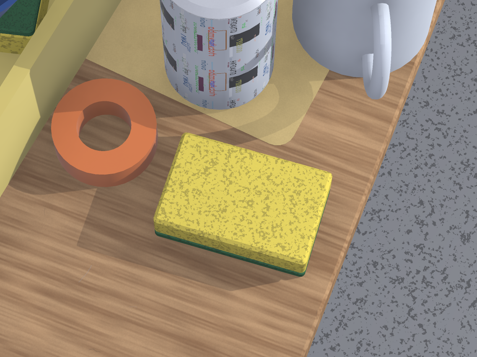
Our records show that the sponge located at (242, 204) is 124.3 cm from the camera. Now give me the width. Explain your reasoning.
Distance ≈ 124.3 cm (from the question)
Edges: (226, 255), (256, 152)
Size in pixels = sqrt((256 - 226)^2 + (255 - 152)^2) = 107 px
Focal length ≈ 1570 px
True size = distance * size in pixels / focal length = 124.3 * 107 / 1570 = 8.5 cm
